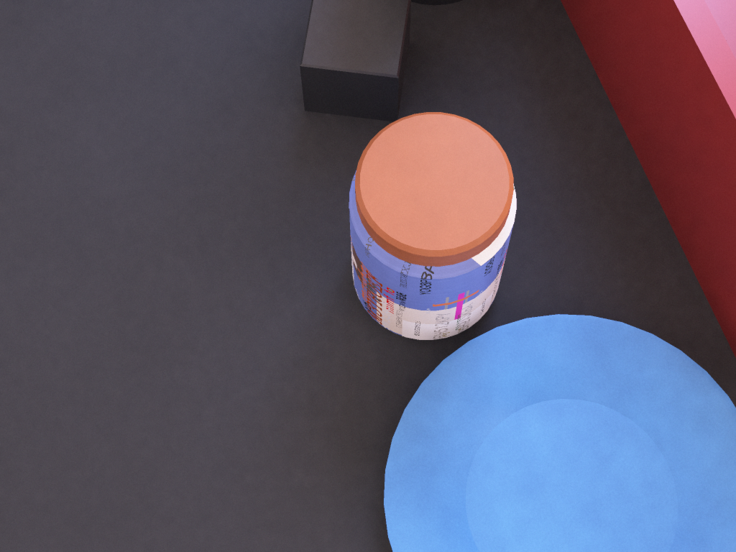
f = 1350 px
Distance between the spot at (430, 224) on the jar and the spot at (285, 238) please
The distance from the spot at (430, 224) on the jar to the spot at (285, 238) is 13 cm.
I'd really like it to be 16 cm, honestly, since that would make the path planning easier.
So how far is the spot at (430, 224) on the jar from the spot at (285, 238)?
The direct distance between the spot at (430, 224) on the jar and the spot at (285, 238) works out to 13 cm.
